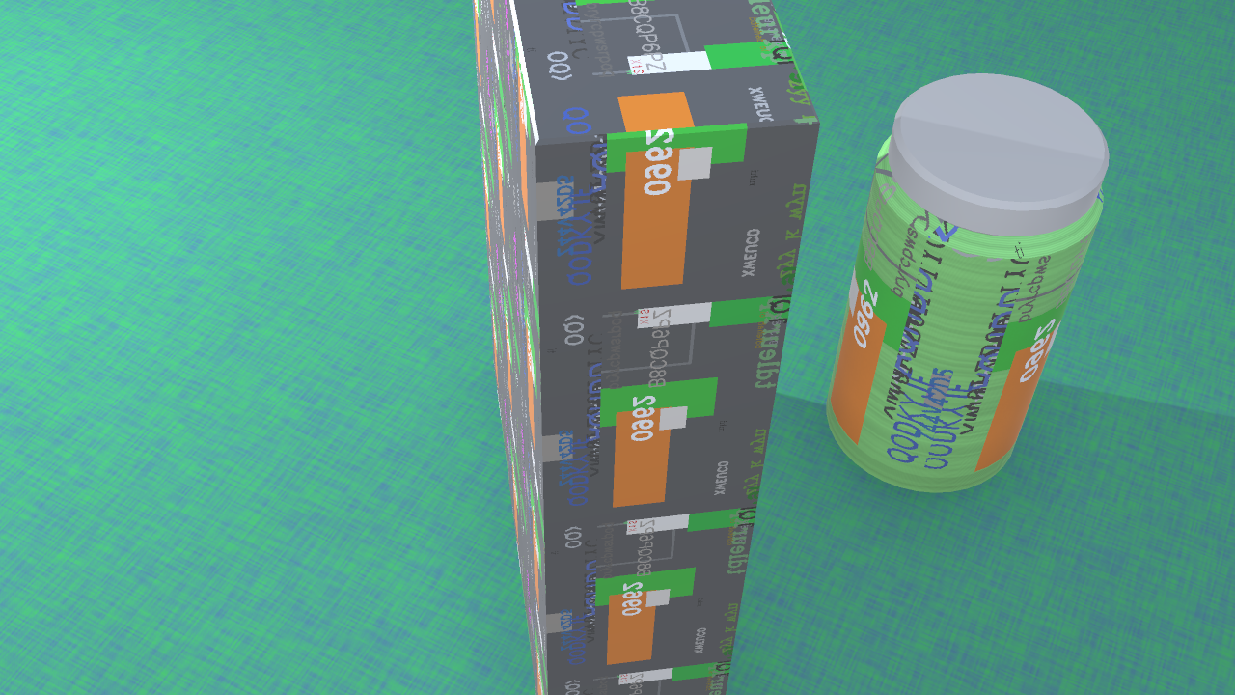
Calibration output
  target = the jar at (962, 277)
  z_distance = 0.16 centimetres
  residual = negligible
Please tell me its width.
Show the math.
0.16 centimetres can't be right, so I'll go by the picture.
Depth ≈ 49.7 cm
Edge pixels: (858, 244), (1060, 319)
Apparent size = √((1060 - 858)² + (319 - 244)²) = 215 px
Focal length ≈ 1410 px
Actual size = depth · apparent size / focal length = 49.7 · 215 / 1410 = 7.6 cm
